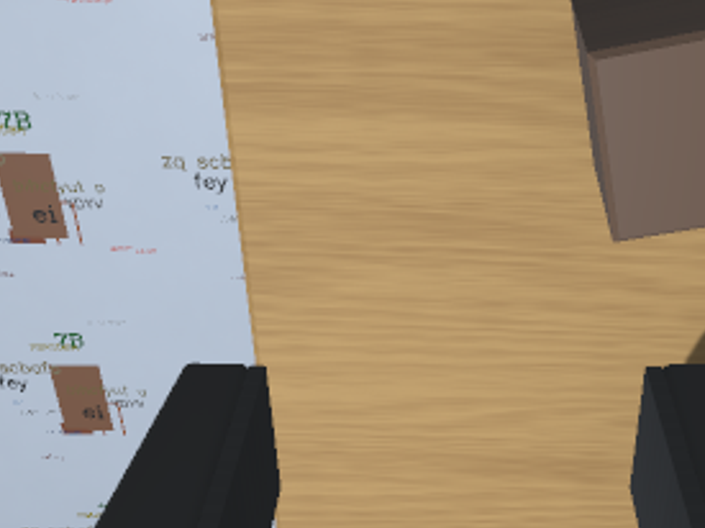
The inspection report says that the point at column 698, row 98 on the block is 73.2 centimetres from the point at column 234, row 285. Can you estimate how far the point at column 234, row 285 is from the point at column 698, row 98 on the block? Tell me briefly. 73.2 centimetres
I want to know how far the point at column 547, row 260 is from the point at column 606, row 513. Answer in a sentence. I get 7.2 centimetres.
